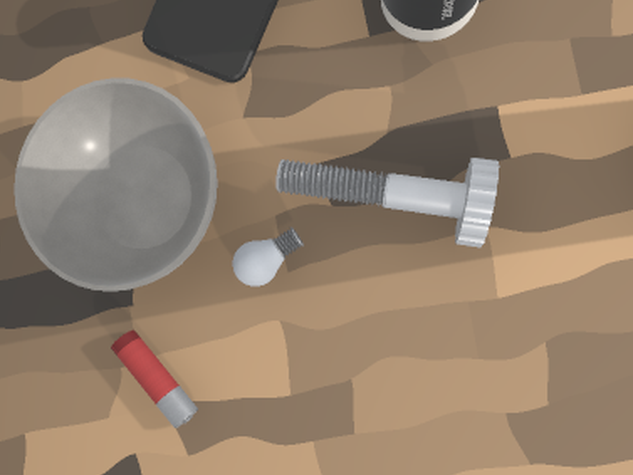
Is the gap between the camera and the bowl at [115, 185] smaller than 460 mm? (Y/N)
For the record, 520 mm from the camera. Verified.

N

